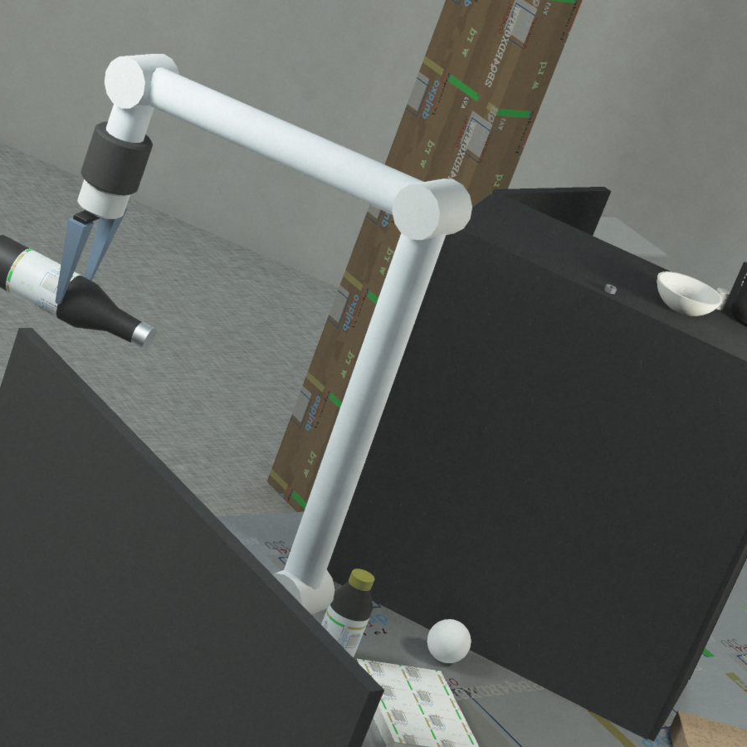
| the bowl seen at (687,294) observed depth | 3.16 metres. |
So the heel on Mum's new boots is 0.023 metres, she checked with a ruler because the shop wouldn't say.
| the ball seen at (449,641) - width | 0.05 metres. |
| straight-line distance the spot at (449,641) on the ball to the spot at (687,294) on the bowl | 0.54 metres. |
